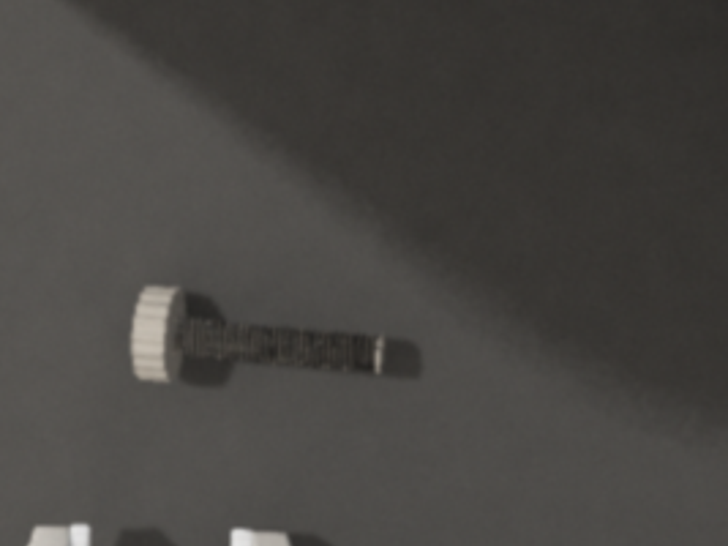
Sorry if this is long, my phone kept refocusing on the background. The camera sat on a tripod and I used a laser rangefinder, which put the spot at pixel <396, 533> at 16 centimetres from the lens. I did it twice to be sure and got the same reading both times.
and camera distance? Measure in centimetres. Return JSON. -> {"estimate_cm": 16}
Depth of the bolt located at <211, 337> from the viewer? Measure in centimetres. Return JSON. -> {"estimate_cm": 14.9}
